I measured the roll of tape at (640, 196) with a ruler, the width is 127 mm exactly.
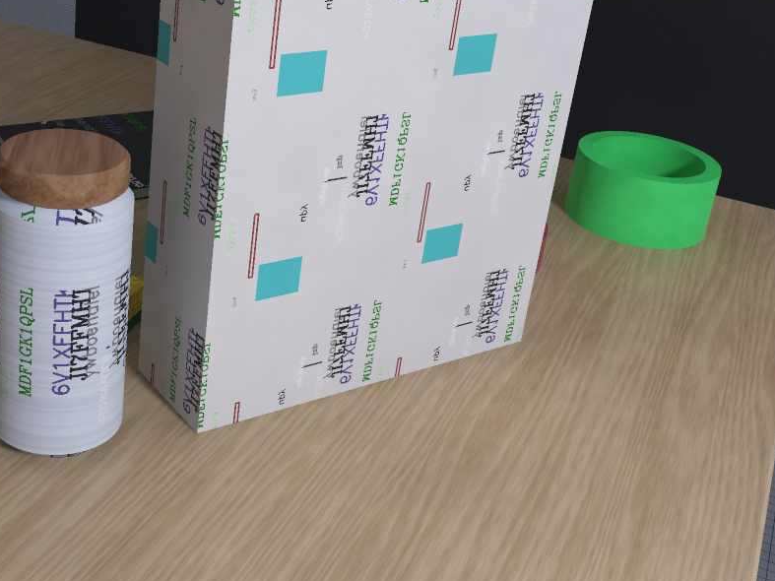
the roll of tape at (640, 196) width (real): 127 mm
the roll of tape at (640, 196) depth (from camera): 1060 mm
